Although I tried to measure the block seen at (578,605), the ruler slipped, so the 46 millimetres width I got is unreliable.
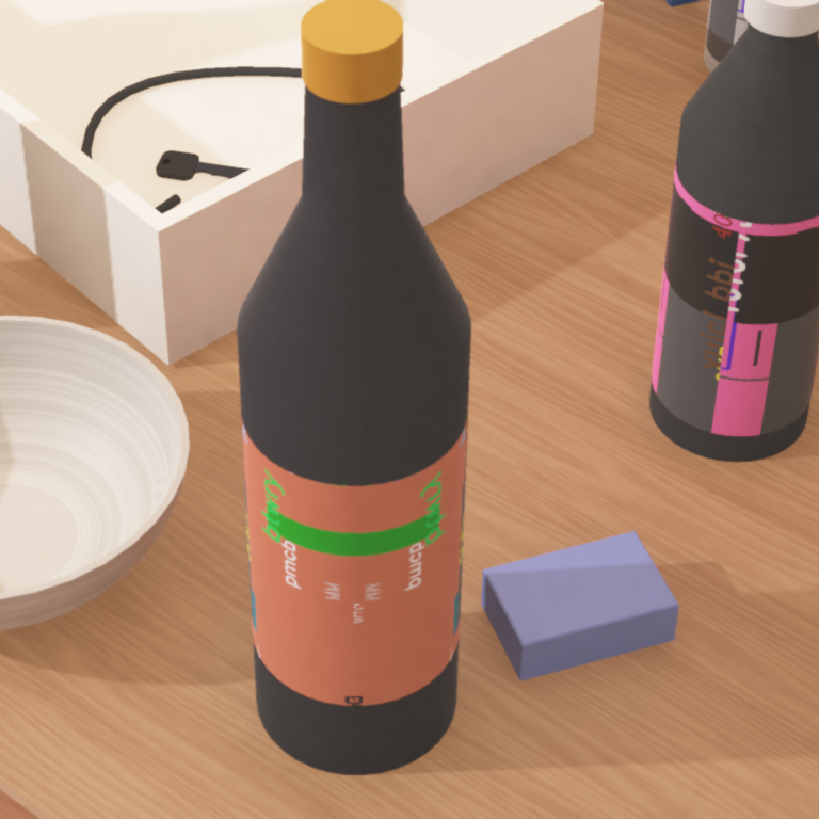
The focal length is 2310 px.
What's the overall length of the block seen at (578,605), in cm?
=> ~6.8 centimeters
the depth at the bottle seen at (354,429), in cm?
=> ~72.7 centimeters
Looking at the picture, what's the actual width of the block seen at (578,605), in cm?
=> ~4.5 centimeters
